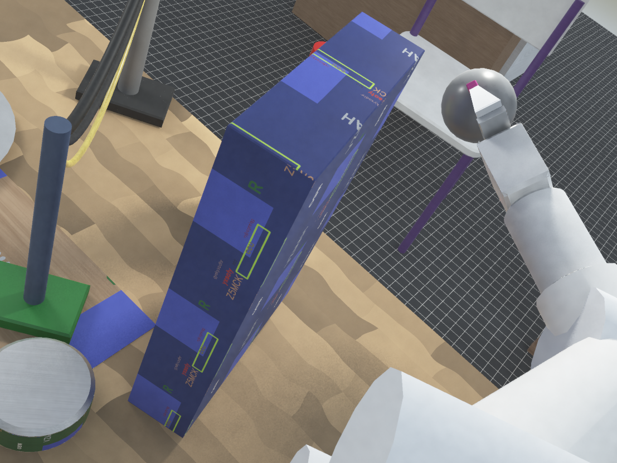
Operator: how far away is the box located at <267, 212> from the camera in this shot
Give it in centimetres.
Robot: 39 cm.
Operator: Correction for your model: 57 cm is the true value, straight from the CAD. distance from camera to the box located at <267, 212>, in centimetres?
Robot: 57 cm.
